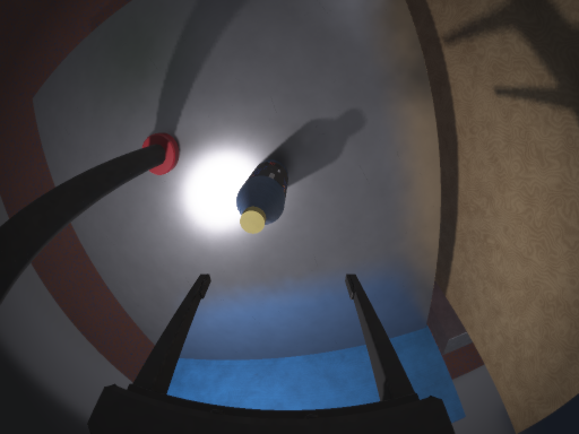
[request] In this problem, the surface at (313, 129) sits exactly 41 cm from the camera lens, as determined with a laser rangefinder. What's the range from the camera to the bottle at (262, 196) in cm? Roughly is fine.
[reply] 29 cm
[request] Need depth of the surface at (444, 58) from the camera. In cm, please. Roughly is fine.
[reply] 41 cm
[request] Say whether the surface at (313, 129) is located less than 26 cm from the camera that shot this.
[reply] no
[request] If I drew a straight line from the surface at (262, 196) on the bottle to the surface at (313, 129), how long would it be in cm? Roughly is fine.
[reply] 20 cm
